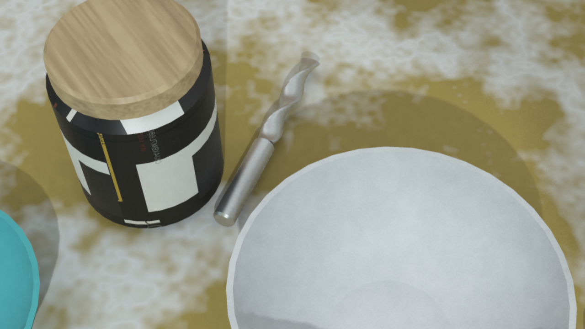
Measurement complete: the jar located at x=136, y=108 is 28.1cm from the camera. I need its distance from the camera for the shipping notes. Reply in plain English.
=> The distance between the lens and the jar located at x=136, y=108 is 28.1cm.
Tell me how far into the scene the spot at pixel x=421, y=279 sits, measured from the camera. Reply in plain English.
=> The spot at pixel x=421, y=279 sits 32.1cm from the camera.
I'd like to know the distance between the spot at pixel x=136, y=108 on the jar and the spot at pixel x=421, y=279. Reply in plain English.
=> Going straight from the spot at pixel x=136, y=108 on the jar to the spot at pixel x=421, y=279 covers 12.4cm.
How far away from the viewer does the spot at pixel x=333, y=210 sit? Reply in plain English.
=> The camera is separated from the spot at pixel x=333, y=210 by 31.8cm.
